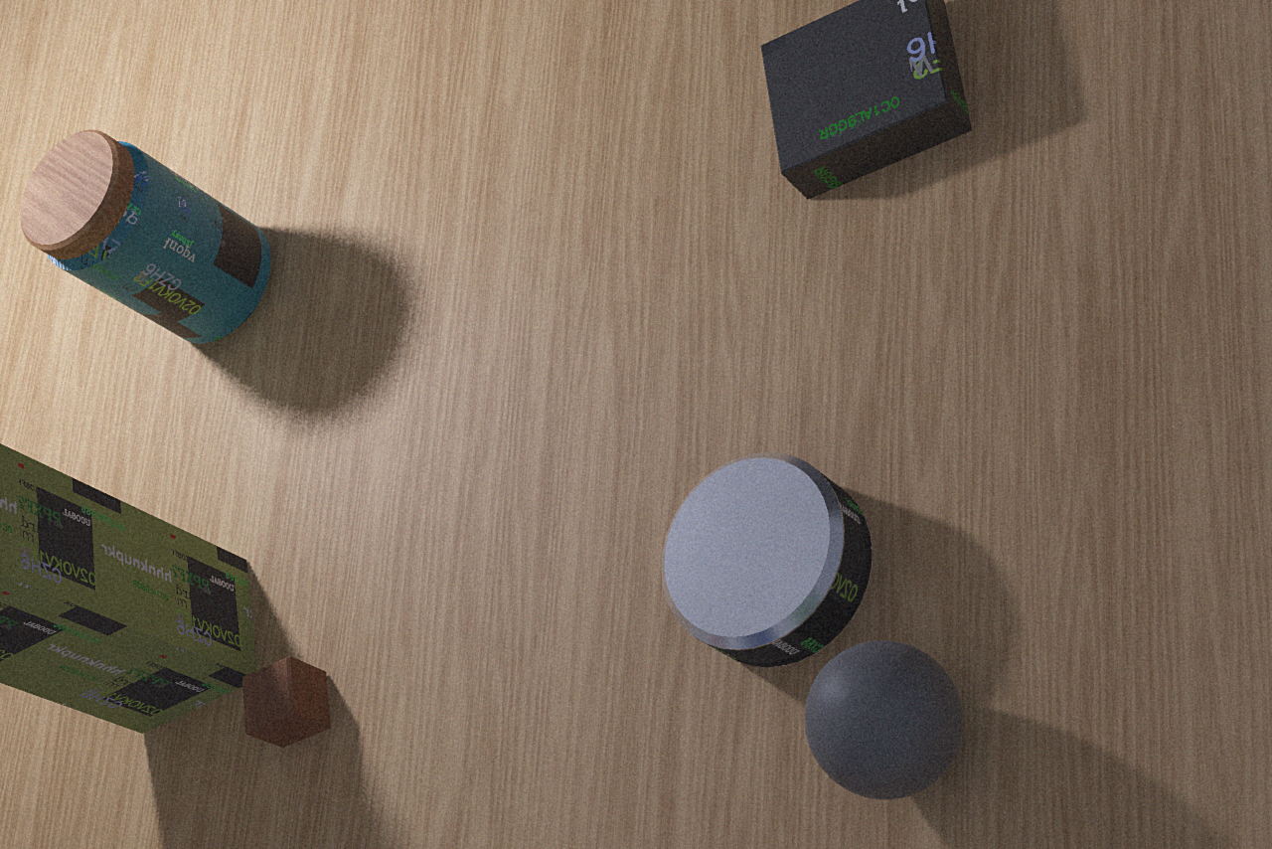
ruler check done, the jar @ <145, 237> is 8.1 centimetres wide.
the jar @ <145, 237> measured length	15 centimetres
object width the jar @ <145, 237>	8.1 centimetres
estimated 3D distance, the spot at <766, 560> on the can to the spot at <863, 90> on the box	25 centimetres
